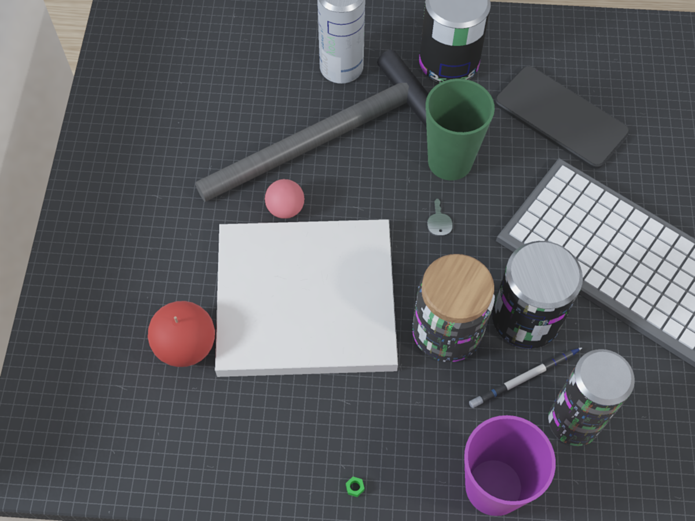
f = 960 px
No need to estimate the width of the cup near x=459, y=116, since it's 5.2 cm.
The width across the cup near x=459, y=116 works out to 5.2 cm.
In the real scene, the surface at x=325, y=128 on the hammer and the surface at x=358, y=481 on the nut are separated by 33 cm, point to point.
